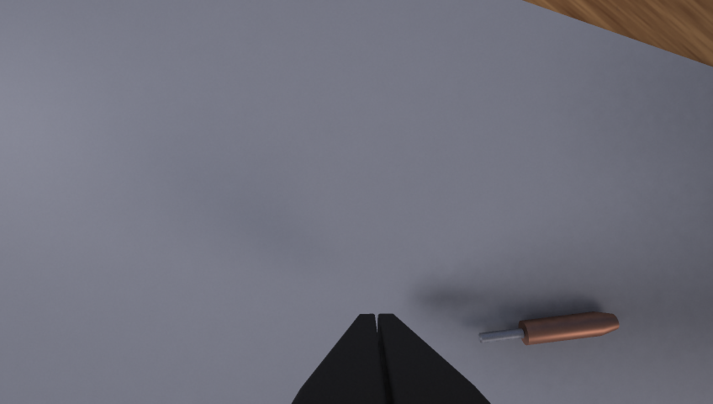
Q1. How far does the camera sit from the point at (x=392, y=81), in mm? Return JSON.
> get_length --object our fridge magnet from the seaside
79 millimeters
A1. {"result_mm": 137}

